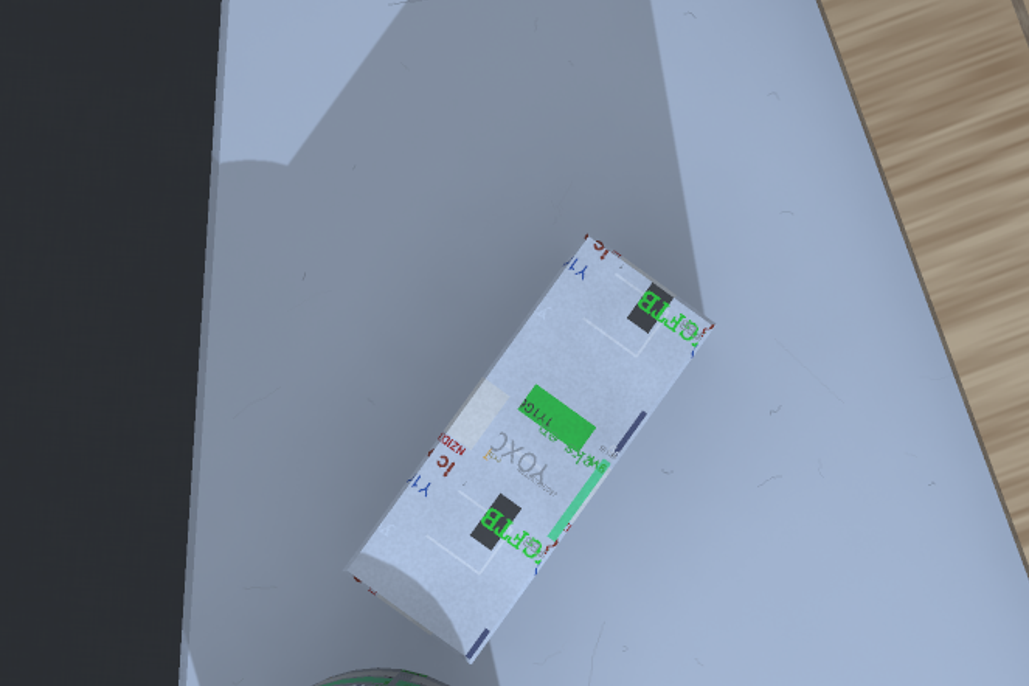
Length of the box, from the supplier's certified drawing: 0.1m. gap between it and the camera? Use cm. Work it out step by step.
True size ≈ 10.0 cm (given)
Opposite edges: (407, 616), (651, 278)
Apparent size = sqrt((651 - 407)^2 + (616 - 278)^2) = 417 px
Focal length ≈ 3750 px
Distance from the camera = focal length * true size / apparent size = 3750 * 10.0 / 417 = 89.9 cm
